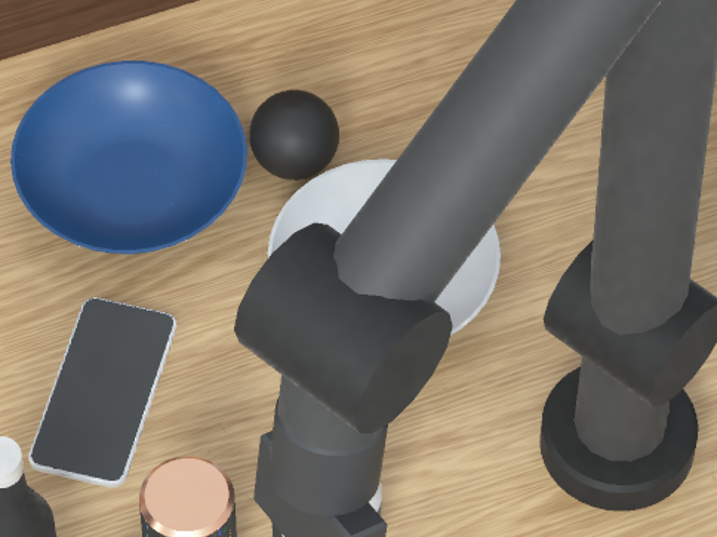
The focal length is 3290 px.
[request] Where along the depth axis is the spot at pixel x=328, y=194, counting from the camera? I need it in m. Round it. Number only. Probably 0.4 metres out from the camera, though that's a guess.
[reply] 2.5
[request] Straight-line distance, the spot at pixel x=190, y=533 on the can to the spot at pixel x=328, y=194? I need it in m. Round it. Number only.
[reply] 0.4
